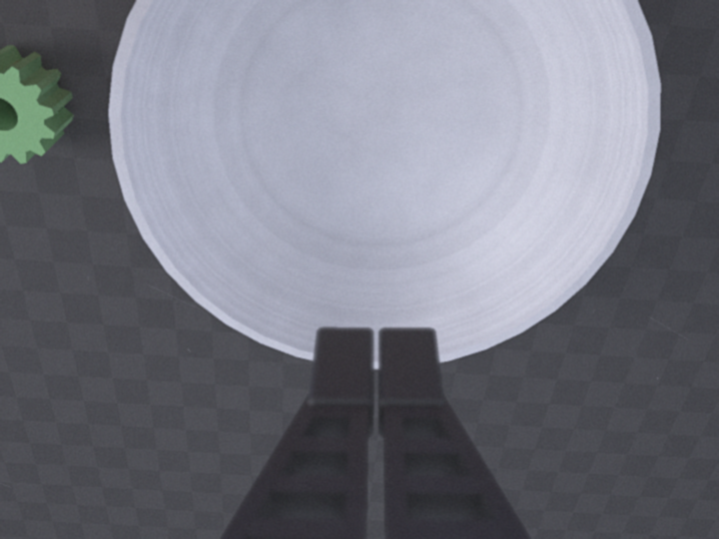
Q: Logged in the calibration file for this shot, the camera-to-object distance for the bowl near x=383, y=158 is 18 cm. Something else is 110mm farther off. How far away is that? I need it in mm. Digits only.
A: 290
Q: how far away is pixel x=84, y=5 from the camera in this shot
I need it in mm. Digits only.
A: 162
